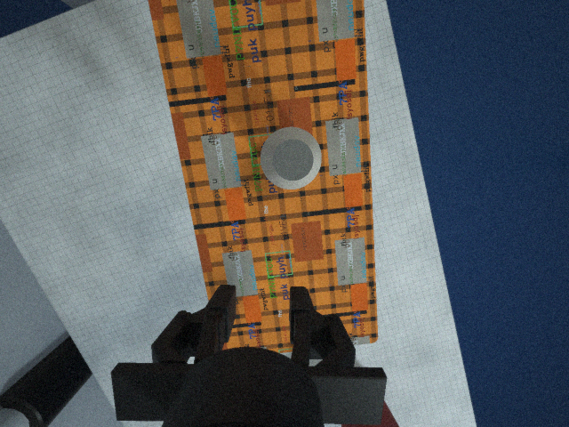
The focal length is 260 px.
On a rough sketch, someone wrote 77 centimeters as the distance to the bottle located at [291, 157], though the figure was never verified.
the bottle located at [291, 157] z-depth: 19 centimeters
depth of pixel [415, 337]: 39 centimeters
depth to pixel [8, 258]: 46 centimeters
